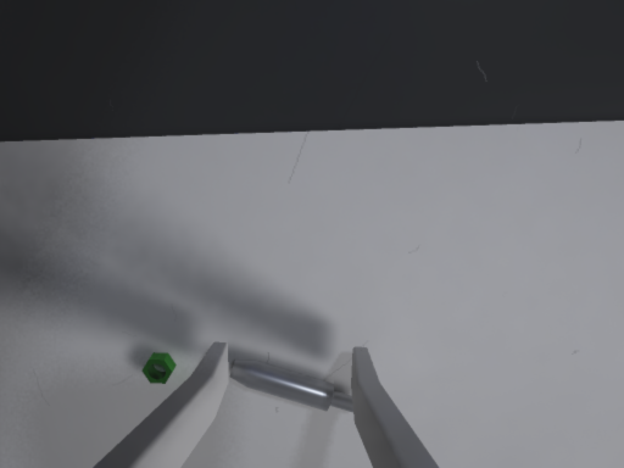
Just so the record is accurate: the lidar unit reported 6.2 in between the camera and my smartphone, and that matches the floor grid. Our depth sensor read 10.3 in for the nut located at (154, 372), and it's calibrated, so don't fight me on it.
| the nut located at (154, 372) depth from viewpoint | 10.3 in. |
